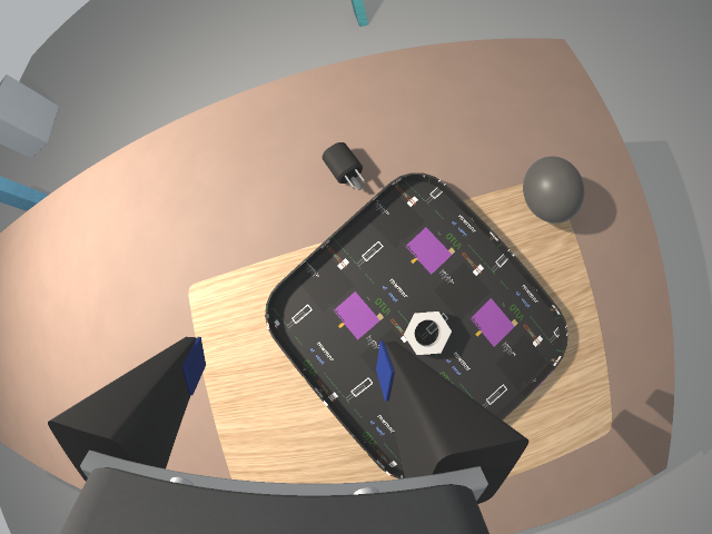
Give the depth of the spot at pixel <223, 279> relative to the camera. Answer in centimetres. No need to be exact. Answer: 35 cm
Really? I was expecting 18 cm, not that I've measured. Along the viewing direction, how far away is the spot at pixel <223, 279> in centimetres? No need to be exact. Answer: 35 cm
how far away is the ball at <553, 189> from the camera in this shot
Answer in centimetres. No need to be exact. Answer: 25 cm
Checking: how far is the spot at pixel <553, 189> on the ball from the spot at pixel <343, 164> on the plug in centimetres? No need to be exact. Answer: 21 cm
